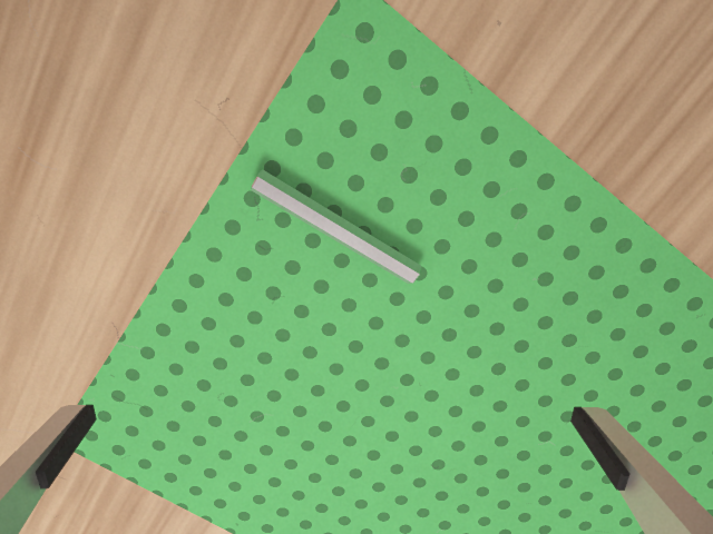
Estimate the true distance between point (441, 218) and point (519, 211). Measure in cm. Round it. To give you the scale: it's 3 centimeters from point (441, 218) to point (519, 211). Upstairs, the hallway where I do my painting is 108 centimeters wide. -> 3
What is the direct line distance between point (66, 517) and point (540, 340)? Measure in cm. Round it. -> 25
